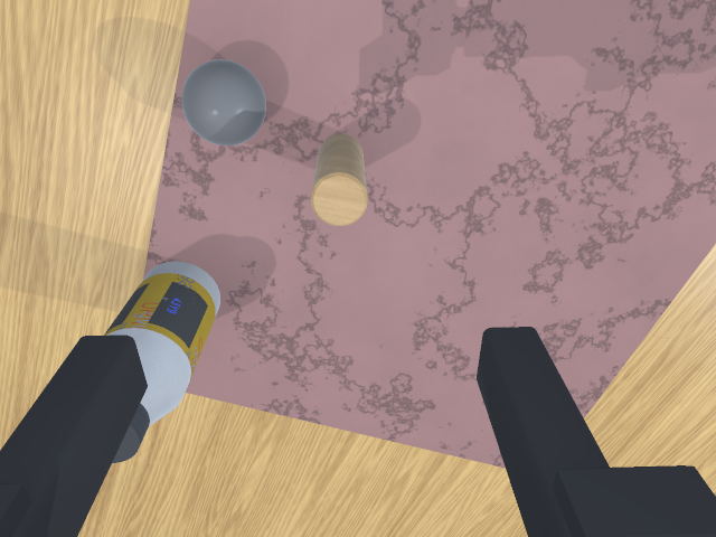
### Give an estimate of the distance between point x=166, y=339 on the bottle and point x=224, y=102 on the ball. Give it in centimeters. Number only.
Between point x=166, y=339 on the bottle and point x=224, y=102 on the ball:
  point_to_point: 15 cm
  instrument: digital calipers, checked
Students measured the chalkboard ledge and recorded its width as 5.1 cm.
15

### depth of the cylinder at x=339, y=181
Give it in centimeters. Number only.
27.8

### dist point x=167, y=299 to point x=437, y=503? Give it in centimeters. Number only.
37.2

